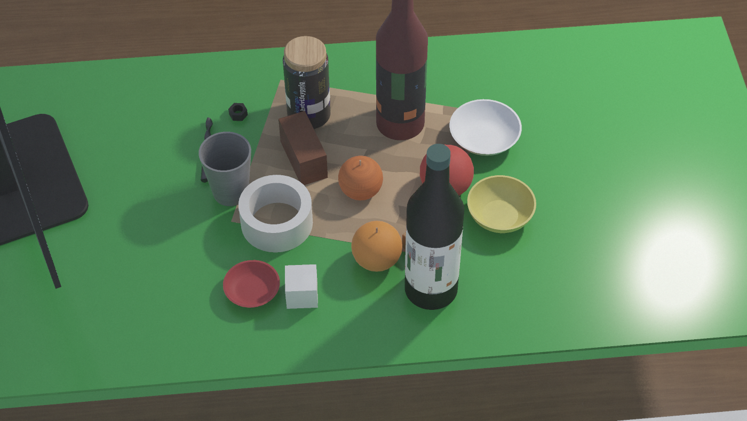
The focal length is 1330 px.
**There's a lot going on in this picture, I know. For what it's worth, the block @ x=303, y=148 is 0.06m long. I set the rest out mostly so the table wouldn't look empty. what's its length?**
0.06m

